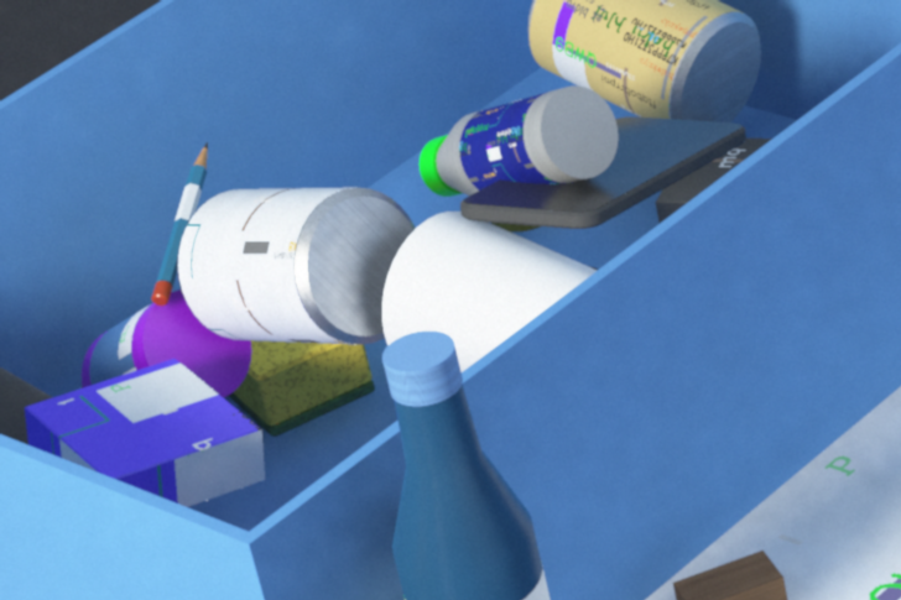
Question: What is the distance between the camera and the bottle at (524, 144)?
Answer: 1.82 m

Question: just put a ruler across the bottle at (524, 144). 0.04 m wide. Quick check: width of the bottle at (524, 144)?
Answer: 0.04 m

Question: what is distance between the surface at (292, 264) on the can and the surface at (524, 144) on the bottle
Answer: 0.13 m

